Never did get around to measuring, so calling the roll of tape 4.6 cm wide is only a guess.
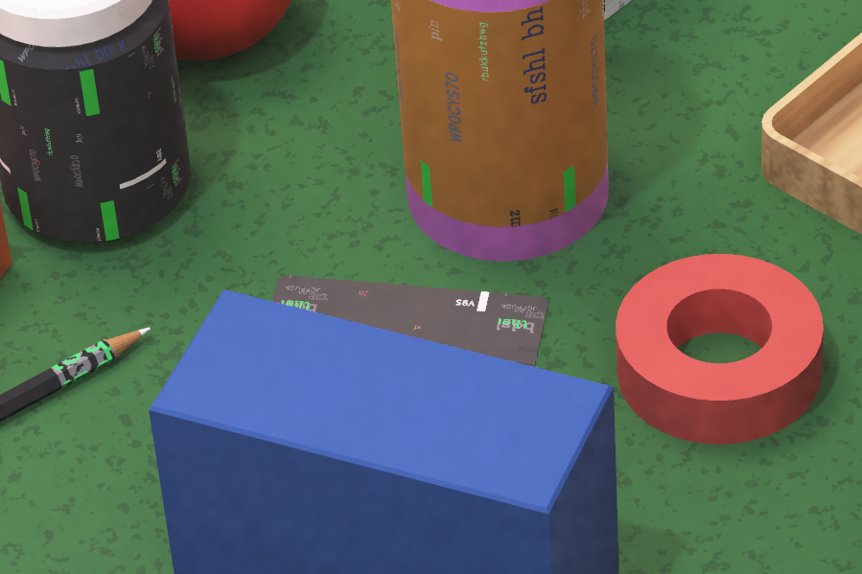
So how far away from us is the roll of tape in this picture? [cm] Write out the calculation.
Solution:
Physical size ≈ 6.2 cm
Endpoints: (617, 349), (822, 349)
Size in the image = 822 - 617 = 205 px
Focal length ≈ 3850 px
Distance = focal length · physical size / size in the image = 3850 · 6.2 / 205 = 116.4 cm
